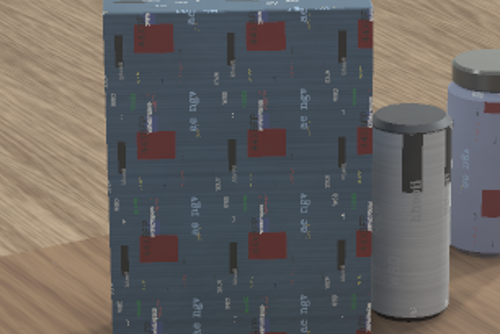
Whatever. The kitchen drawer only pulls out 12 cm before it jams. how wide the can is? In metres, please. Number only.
0.05
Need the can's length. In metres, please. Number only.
0.14
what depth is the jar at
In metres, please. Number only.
1.73
